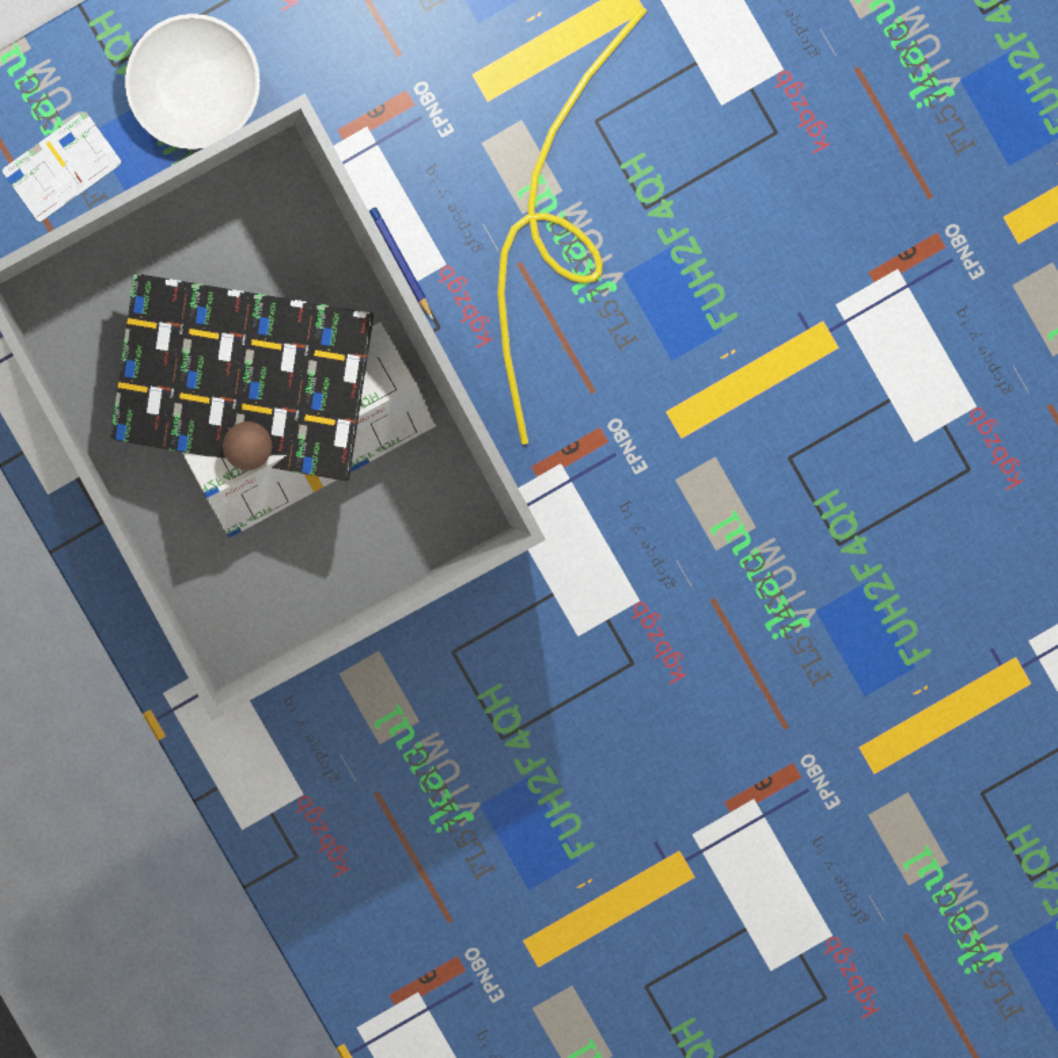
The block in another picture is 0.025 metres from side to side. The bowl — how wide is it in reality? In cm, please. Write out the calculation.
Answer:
Distance from the camera ≈ 372.2 cm
Opposite edges: (134, 111), (251, 47)
Size in pixels = √((251 − 134)² + (111 − 47)²) = 133 px
Focal length ≈ 4470 px
Actual size = distance from the camera × size in pixels ÷ focal length = 372.2 × 133 ÷ 4470 = 11.1 cm
